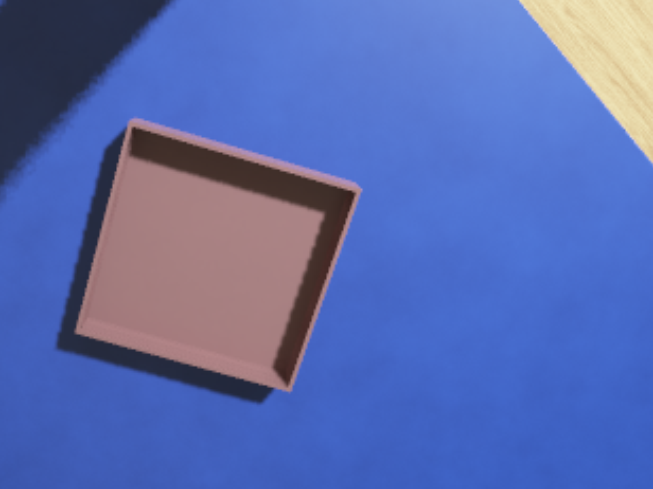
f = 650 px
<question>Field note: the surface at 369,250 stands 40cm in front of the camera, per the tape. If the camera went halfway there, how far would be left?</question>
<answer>Going by the figure you gave, it's 20cm.</answer>
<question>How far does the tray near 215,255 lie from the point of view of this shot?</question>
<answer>That's 38.4cm.</answer>
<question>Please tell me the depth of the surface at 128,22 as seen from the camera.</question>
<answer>The depth is 34.4cm.</answer>
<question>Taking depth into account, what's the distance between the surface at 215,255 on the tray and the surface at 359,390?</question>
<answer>I get 12.9cm.</answer>
